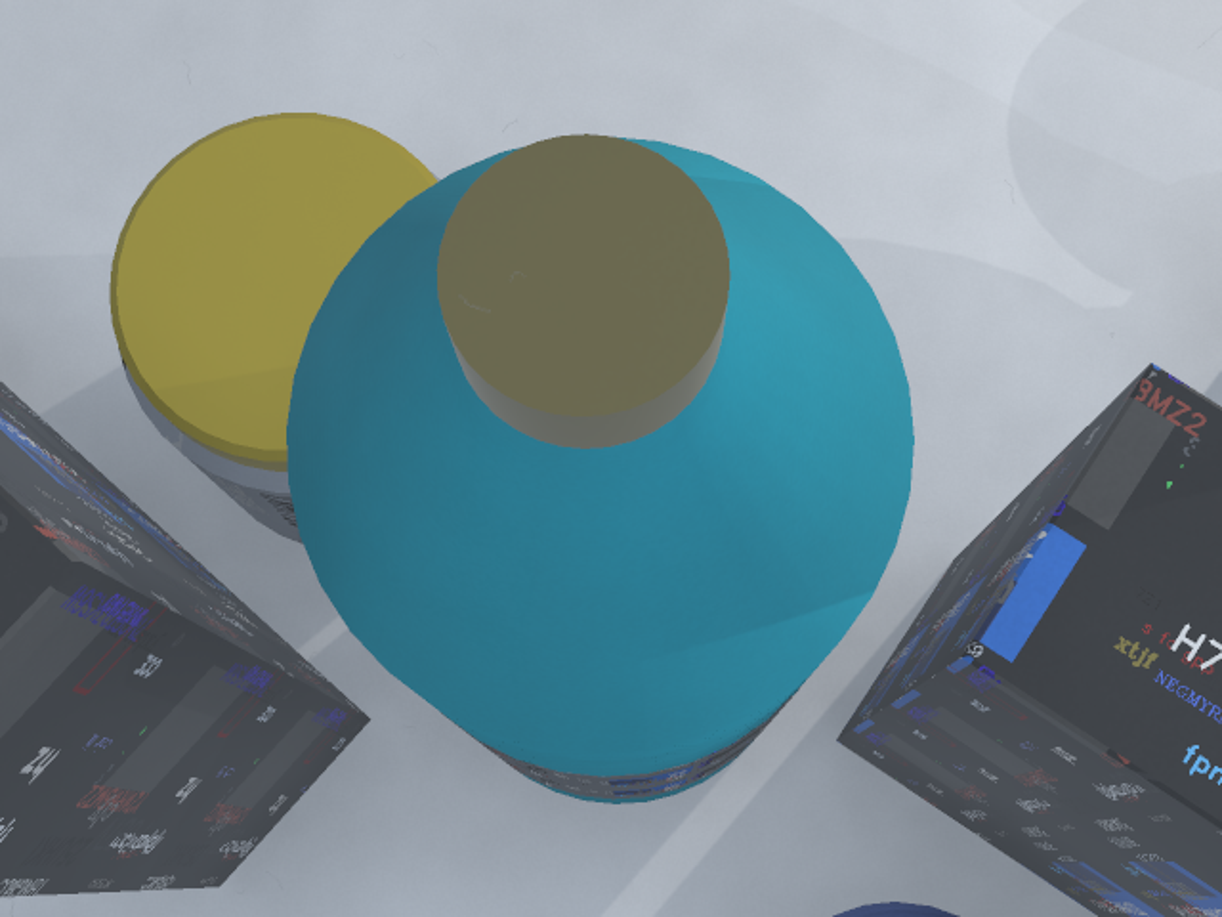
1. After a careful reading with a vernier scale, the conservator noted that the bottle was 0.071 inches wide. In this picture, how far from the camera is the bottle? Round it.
around 9 inches
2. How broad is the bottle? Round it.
That 0.071 inches doesn't fit this picture. I'd estimate 3 inches.
